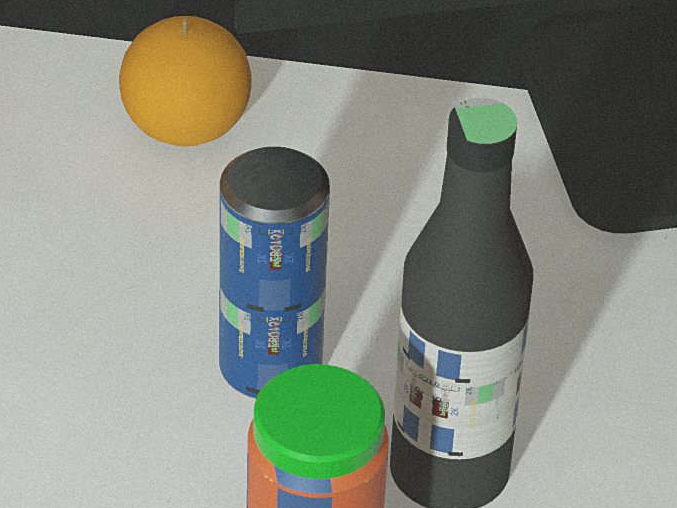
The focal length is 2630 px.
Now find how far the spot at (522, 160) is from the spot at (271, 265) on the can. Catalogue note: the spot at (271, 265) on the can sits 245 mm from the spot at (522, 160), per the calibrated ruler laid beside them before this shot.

245 mm

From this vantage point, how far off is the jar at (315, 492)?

1110 mm

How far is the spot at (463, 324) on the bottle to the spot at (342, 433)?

81 mm

